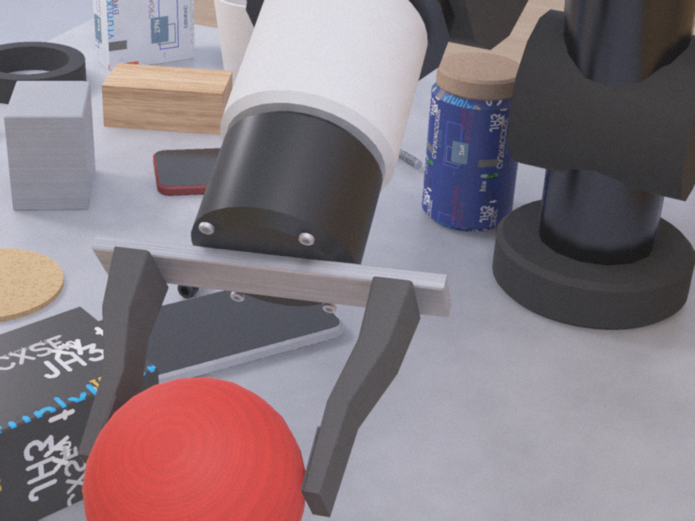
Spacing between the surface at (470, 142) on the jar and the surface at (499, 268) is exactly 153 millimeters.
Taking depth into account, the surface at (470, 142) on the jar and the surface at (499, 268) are 153 millimeters apart.
